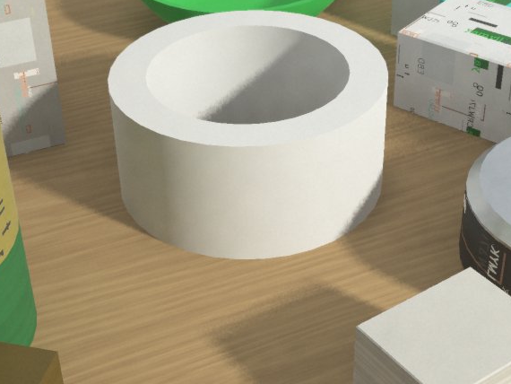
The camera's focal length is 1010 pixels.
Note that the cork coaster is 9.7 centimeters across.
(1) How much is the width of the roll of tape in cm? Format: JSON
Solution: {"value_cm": 9.8}
